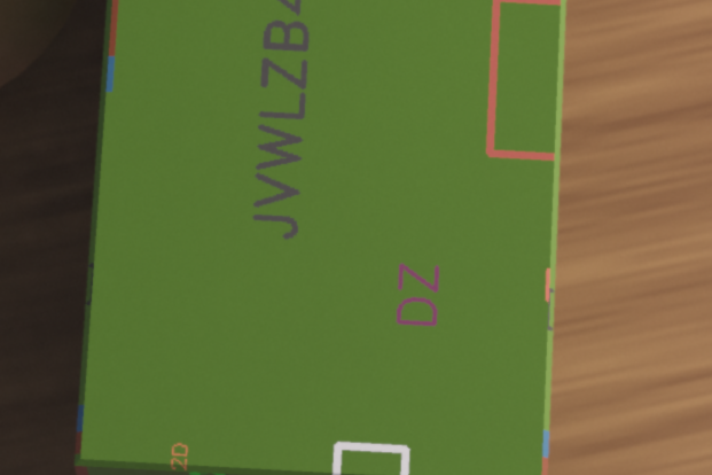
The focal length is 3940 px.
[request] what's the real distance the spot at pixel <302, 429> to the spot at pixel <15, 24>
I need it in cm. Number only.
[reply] 21.2
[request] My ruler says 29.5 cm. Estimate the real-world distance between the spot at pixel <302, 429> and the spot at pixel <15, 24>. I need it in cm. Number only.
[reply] 29.5
